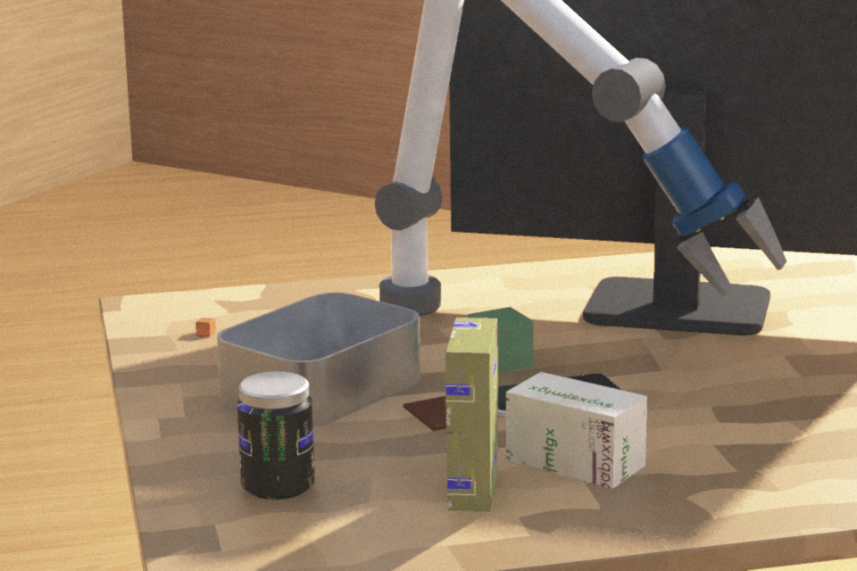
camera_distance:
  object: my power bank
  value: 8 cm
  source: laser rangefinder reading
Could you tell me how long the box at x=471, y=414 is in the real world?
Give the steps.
Distance from the camera ~ 183.3 cm
Opposite edges: (470, 317), (472, 510)
Apparent size = sqrt((472 - 470)**2 + (510 - 317)**2) = 193 px
Focal length ~ 1890 px
True size = distance from the camera * apparent size / focal length = 183.3 * 193 / 1890 = 18.7 cm
